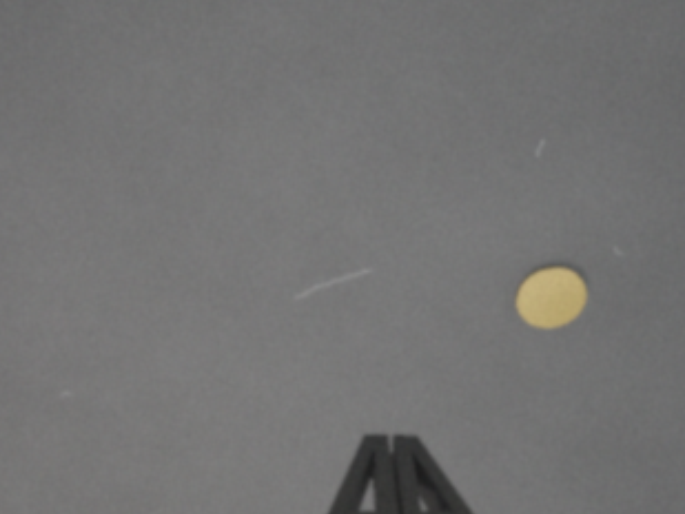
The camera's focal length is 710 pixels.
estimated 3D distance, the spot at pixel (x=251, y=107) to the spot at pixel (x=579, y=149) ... 8.8 centimeters
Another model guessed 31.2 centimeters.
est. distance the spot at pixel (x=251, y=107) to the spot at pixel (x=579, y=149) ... 8.8 centimeters
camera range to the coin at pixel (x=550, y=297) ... 21.1 centimeters
